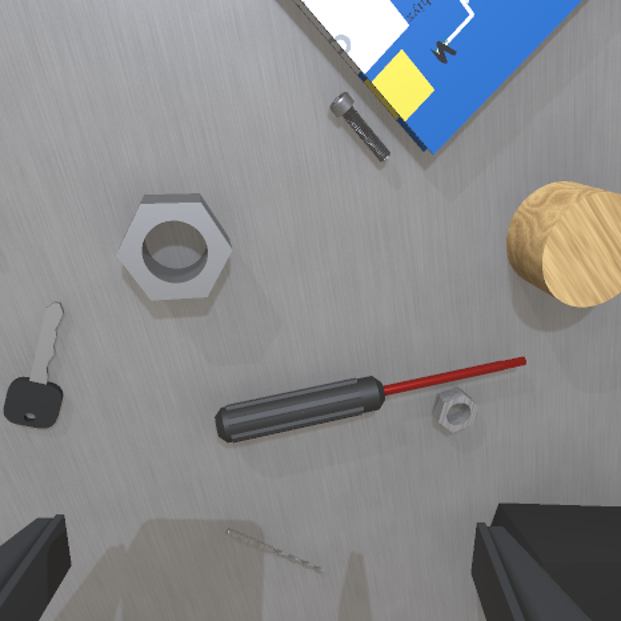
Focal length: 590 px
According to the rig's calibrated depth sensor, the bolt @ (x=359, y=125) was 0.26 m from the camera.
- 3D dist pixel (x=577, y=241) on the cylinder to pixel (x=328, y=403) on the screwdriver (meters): 0.14
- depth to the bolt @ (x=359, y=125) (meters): 0.26
